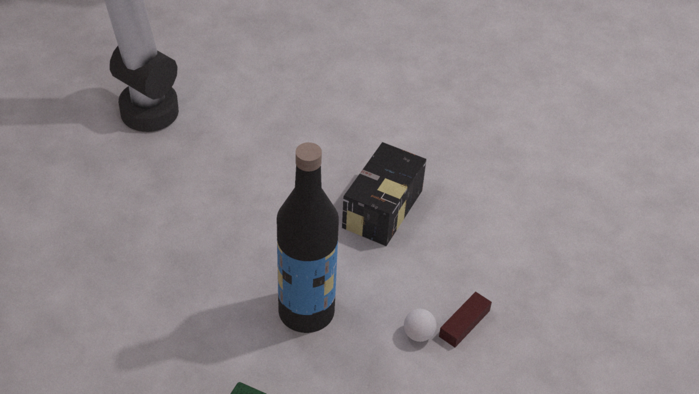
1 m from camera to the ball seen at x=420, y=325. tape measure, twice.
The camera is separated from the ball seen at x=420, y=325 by 1 m.
